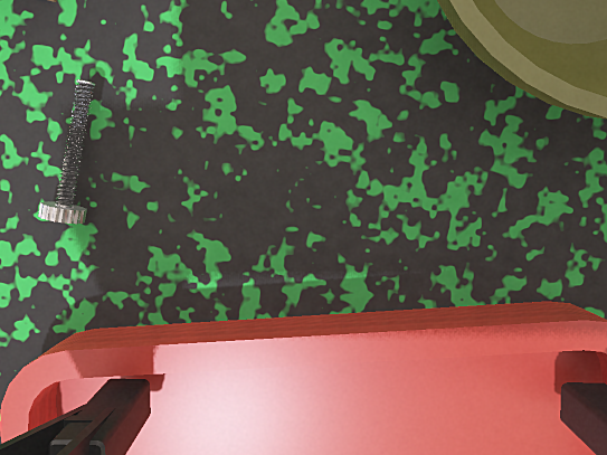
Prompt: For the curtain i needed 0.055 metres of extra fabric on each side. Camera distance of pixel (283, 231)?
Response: 0.112 metres from the camera.

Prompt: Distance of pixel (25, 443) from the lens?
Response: The camera is 0.08 metres from pixel (25, 443).

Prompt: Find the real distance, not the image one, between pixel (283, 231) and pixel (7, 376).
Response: Close to 0.074 metres.

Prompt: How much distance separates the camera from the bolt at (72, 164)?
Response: Looks like 0.105 metres.

